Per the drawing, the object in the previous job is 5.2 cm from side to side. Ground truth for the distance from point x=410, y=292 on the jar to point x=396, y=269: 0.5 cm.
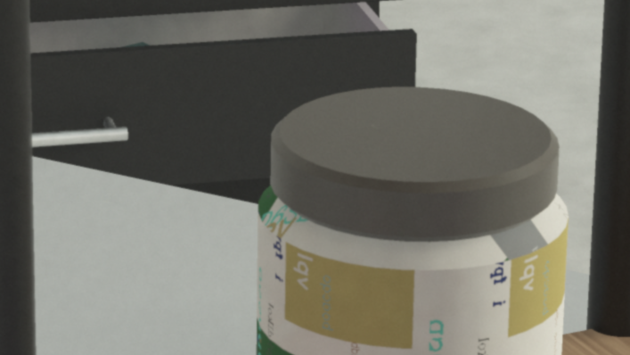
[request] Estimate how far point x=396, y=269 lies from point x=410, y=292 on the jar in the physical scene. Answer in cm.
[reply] 0.5 cm
